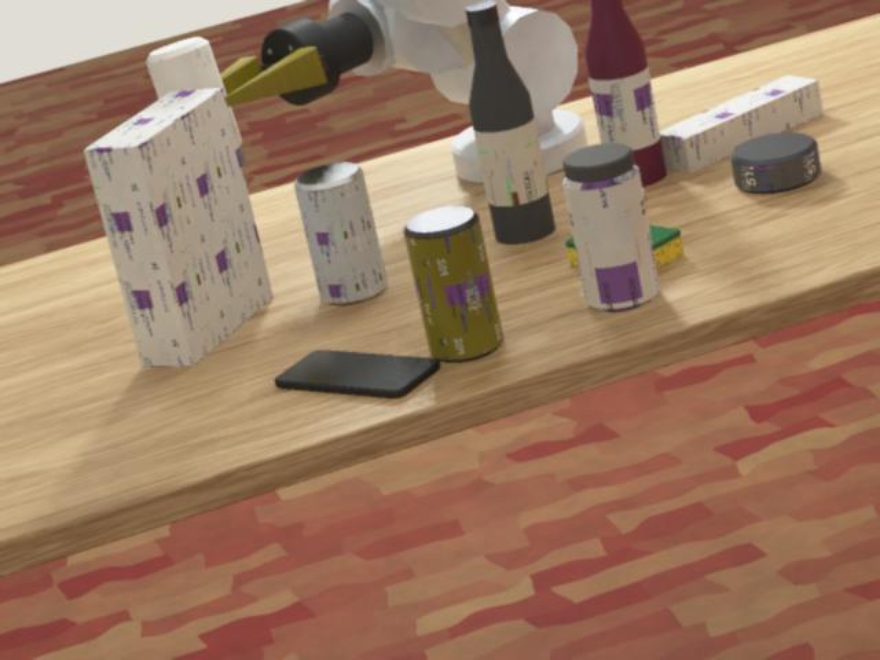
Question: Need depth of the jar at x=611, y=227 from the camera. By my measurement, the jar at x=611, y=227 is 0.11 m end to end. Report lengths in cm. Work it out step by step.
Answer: Real size = 11.0 cm (your figure)
Edge pixels: (595, 144), (625, 309)
Size in the image = sqrt((625 - 595)^2 + (309 - 144)^2) = 168 px
Focal length: about 2350 px
Distance = focal length * real size / size in the image = 2350 * 11.0 / 168 = 153.9 cm
